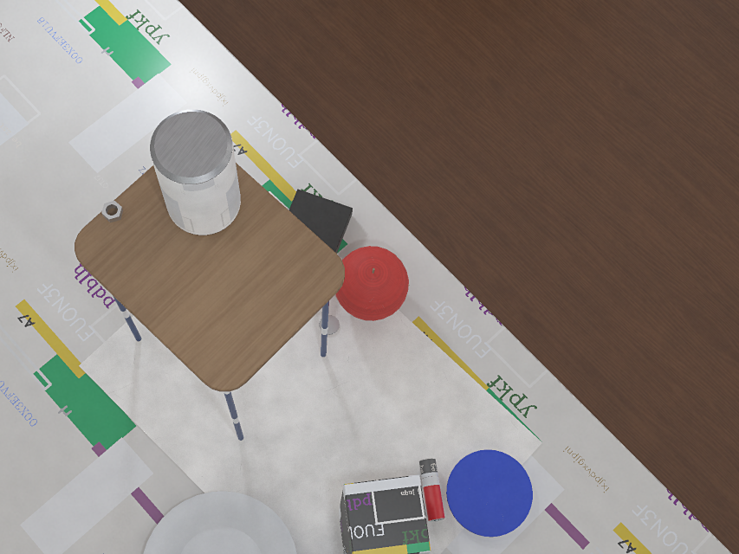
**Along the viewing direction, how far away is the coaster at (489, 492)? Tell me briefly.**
It's about 49.2 in away.

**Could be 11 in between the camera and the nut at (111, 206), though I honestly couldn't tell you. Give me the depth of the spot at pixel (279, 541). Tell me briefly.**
Depth: 47.7 in.

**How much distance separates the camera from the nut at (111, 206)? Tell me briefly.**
40.2 in, roughly.

